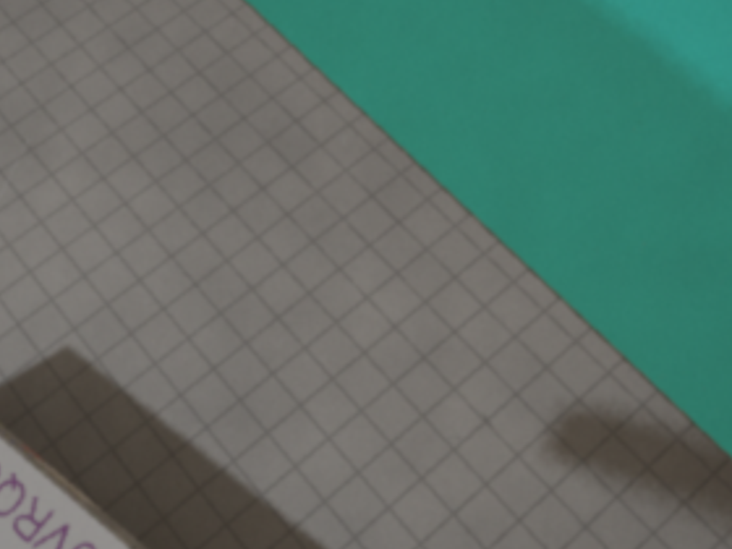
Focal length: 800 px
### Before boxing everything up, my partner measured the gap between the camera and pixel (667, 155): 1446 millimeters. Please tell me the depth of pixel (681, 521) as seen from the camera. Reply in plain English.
That's 273 millimeters.

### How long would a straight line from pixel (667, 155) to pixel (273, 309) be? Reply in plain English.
I get 1294 millimeters.

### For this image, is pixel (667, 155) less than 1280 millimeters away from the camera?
no

